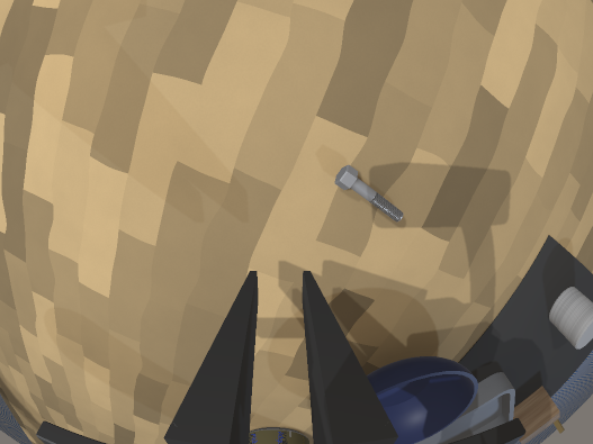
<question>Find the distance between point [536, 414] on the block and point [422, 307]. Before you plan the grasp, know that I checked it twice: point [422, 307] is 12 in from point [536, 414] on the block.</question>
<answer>12 in</answer>
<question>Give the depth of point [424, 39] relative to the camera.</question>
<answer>~4.5 in</answer>
